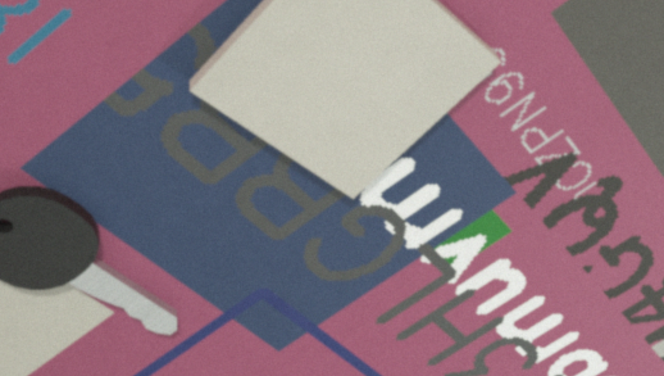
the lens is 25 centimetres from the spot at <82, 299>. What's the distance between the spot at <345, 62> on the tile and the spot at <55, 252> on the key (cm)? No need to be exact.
9 centimetres

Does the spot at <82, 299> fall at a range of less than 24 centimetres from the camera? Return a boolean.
false

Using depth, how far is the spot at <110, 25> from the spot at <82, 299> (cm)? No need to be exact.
8 centimetres

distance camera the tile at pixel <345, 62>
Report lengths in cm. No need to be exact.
21 centimetres

